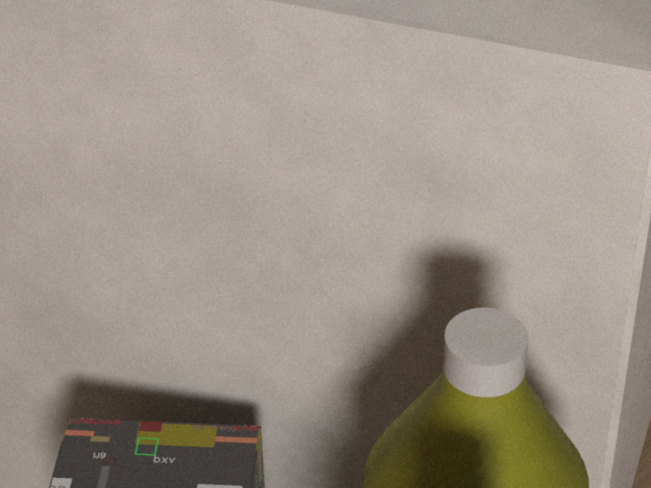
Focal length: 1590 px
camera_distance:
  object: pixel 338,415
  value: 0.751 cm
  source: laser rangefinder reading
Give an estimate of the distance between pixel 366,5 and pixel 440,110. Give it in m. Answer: ~0.049 m
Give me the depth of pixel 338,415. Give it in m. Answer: That 0.751 cm doesn't fit this picture. I'd estimate 0.751 m.
